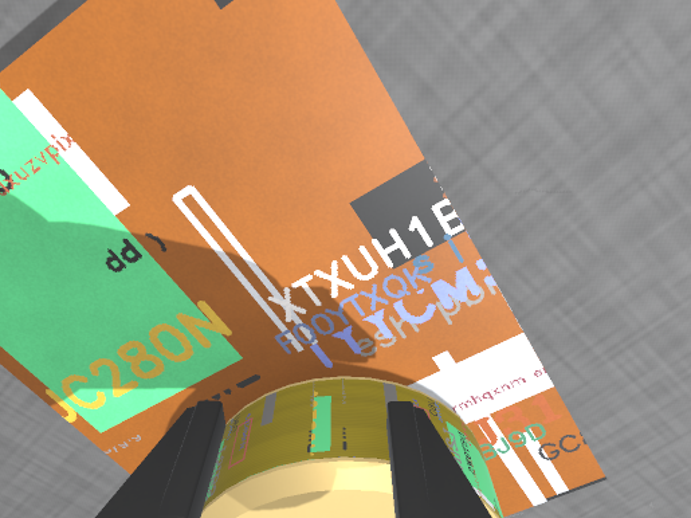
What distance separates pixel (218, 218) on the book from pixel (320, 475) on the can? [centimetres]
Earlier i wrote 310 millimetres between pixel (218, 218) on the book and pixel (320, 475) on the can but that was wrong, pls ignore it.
6.3 cm
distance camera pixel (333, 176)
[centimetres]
11.1 cm
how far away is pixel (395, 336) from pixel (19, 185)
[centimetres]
9.9 cm
